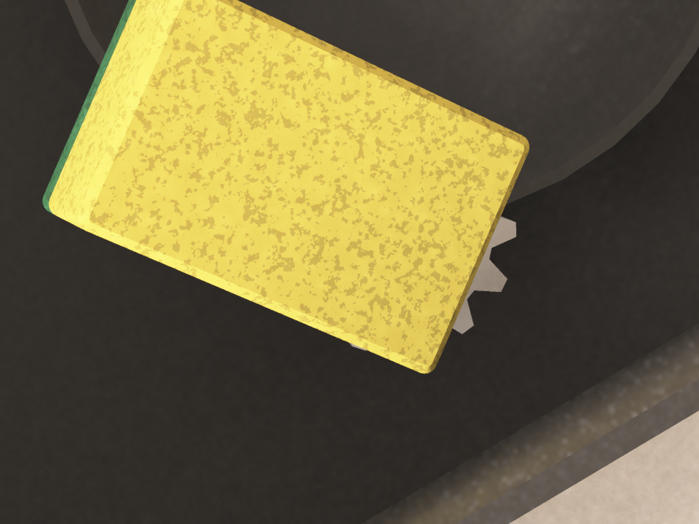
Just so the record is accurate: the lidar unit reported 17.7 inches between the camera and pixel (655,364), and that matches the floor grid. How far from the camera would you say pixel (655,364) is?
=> The camera sees pixel (655,364) at a depth of 17.7 inches.
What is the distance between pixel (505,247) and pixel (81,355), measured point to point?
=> The segment joining pixel (505,247) and pixel (81,355) has a length of 3.6 inches.
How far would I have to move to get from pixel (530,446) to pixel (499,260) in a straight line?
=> The straight-line distance between pixel (530,446) and pixel (499,260) is 2.8 inches.
